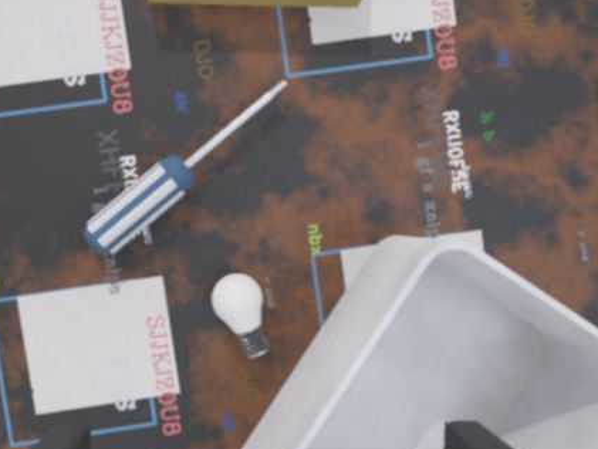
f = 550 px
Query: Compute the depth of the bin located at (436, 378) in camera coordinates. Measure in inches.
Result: In camera coordinates, the bin located at (436, 378) has a depth of 11.8 in.
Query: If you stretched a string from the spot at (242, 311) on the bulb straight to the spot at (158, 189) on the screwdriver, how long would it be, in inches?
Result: Between the spot at (242, 311) on the bulb and the spot at (158, 189) on the screwdriver, the distance is 2.9 in.
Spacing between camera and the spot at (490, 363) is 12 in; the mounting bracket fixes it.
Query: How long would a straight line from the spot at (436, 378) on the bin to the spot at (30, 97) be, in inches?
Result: The distance from the spot at (436, 378) on the bin to the spot at (30, 97) is 10.4 in.
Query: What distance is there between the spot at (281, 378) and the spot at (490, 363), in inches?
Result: The Euclidean distance from the spot at (281, 378) to the spot at (490, 363) measures 4.5 in.
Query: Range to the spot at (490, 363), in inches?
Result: The camera sees the spot at (490, 363) at a depth of 12 in.
